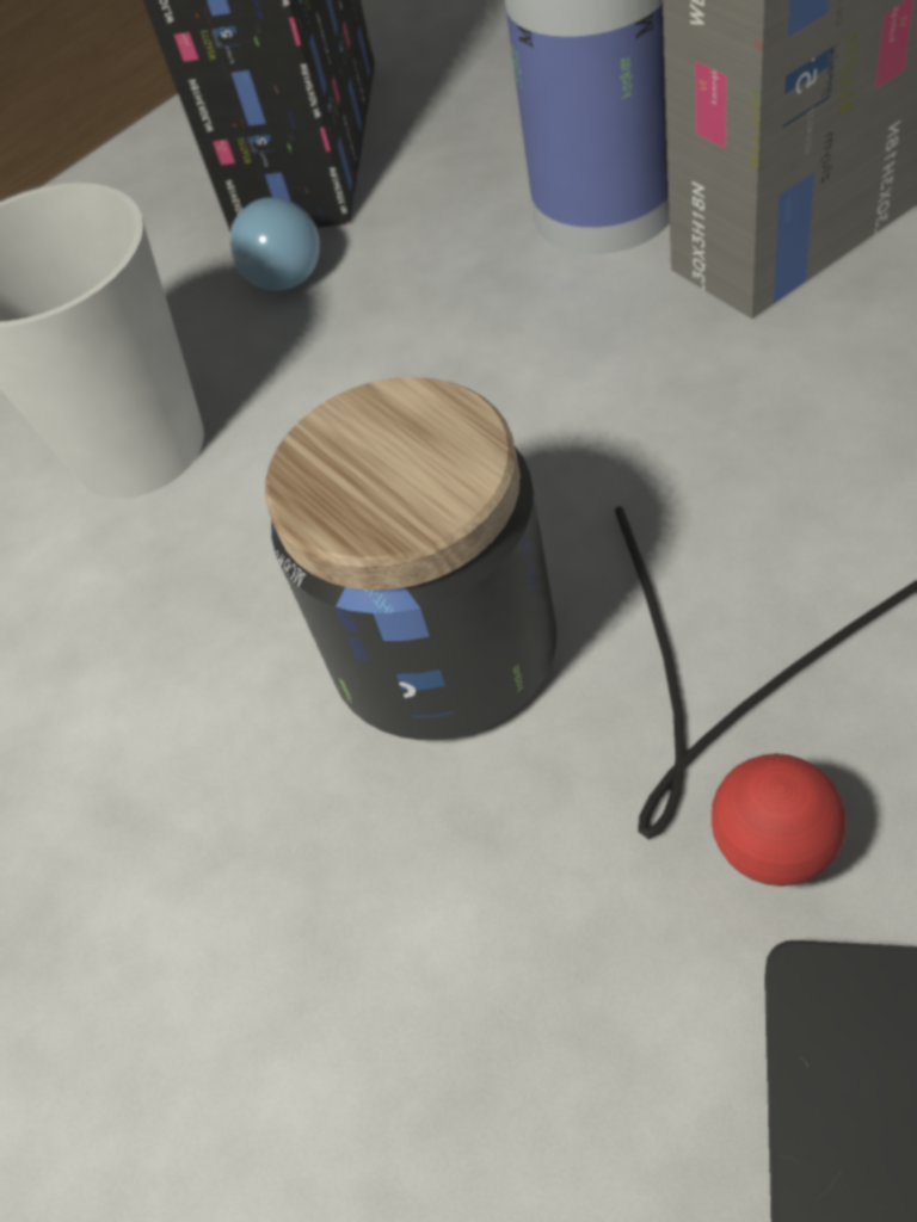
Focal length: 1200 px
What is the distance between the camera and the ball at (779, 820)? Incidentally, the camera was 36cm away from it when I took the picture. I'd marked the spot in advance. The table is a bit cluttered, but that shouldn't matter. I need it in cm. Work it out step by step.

Distance ≈ 36.0 cm, as given
There's nothing to calculate: the depth is 36.0 cm.
